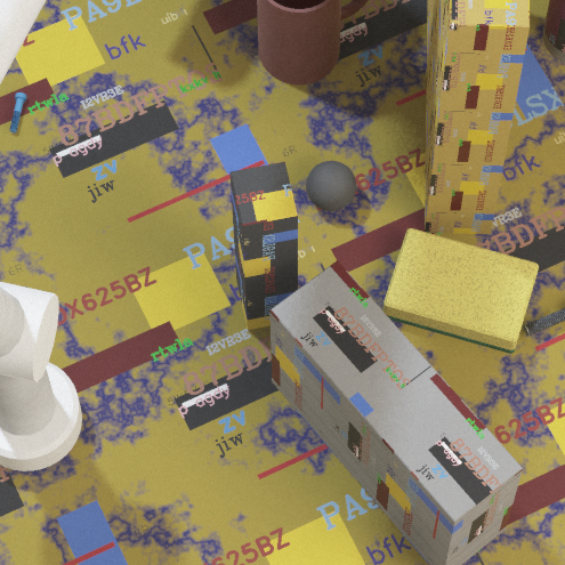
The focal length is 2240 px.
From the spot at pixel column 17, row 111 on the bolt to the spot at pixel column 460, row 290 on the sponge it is 0.39 meters.
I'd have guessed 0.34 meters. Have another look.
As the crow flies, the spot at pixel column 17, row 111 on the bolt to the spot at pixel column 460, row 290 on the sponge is 0.39 meters.
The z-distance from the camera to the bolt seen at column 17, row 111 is 1.82 meters.
